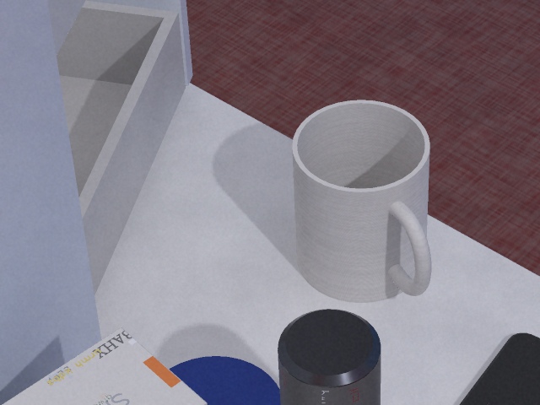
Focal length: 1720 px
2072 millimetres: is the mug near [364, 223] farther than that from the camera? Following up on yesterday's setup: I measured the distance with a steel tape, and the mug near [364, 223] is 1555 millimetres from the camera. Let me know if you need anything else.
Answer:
nope
